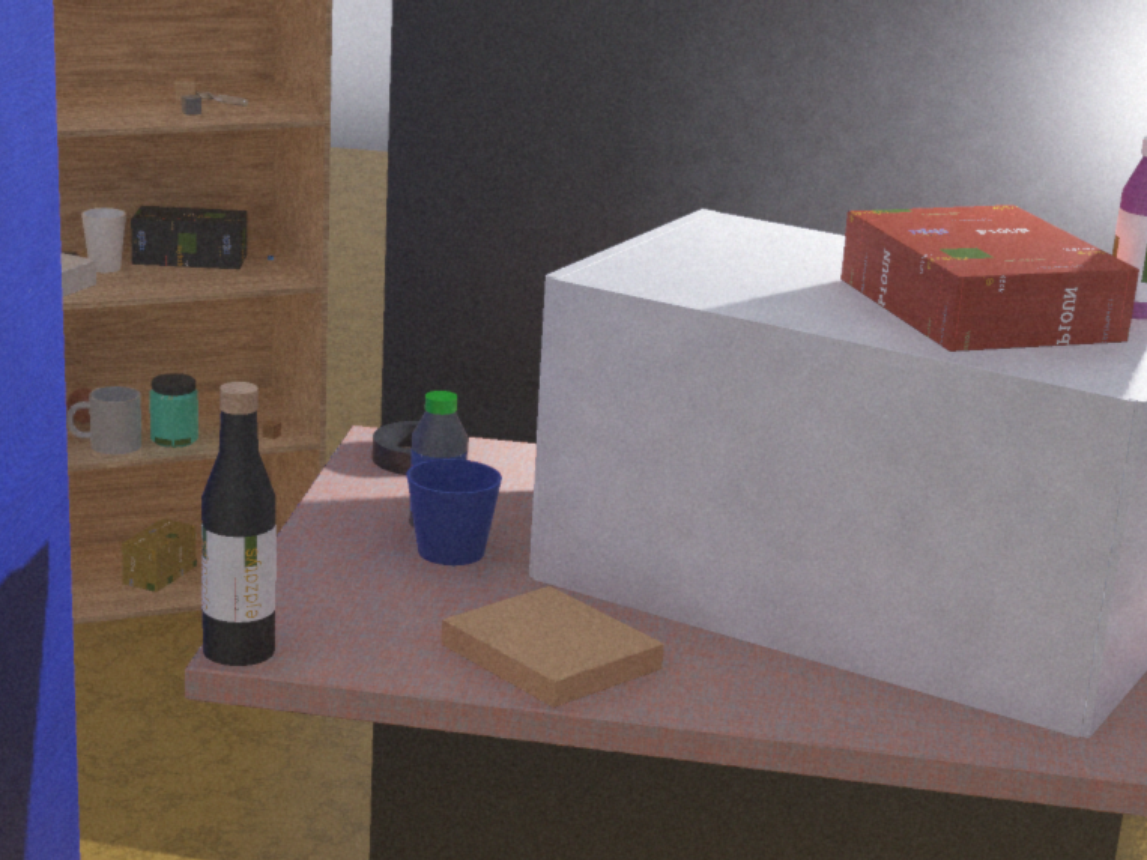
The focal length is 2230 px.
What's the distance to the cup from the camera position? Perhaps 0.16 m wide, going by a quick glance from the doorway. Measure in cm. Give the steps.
Real size ≈ 7.4 cm
Edge pixels: (412, 511), (493, 511)
Size in pixels = 493 - 412 = 81 px
Distance = focal length * real size / size in pixels = 2230 * 7.4 / 81 = 203.7 cm
